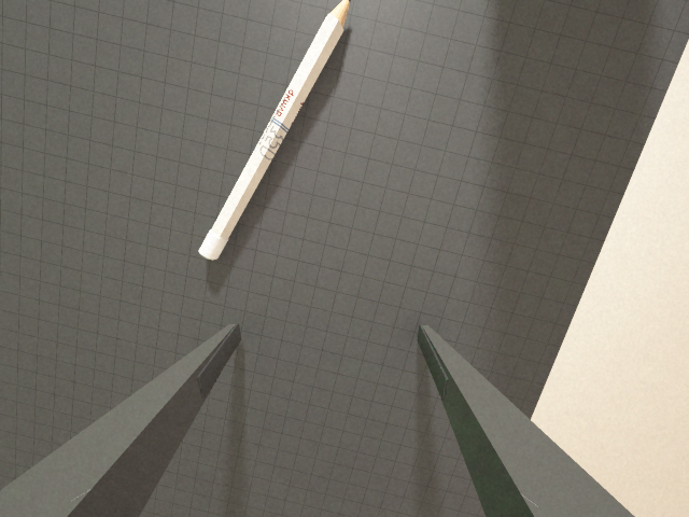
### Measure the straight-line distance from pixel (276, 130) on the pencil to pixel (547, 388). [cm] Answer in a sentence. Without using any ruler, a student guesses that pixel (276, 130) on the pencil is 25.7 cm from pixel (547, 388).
That's roughly 145.8cm.

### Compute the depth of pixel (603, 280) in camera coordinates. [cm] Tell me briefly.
Approximately 99cm.

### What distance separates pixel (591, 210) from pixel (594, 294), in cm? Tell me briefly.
Looks like 125cm.

